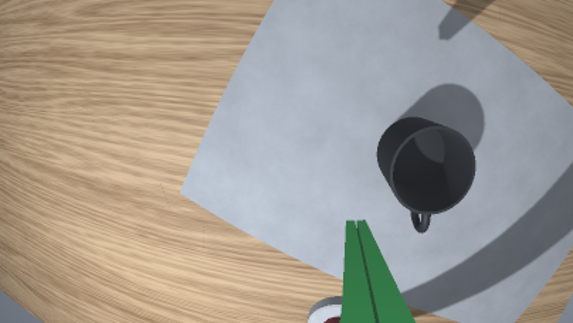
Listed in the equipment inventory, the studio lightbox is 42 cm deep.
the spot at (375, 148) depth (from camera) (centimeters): 35
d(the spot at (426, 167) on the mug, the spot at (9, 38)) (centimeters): 80
